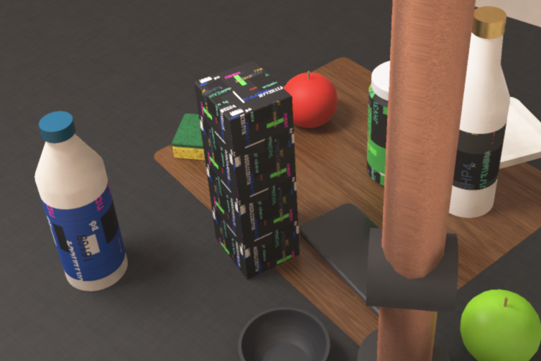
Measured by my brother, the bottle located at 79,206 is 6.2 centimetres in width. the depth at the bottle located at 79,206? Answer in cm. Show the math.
True size = 6.2 cm (from the question)
Endpoints: (44, 209), (111, 192)
Size in the image = sqrt((111 - 44)^2 + (209 - 192)^2) = 69 px
Focal length: about 800 px
Depth = focal length * true size / size in the image = 800 * 6.2 / 69 = 71.9 cm
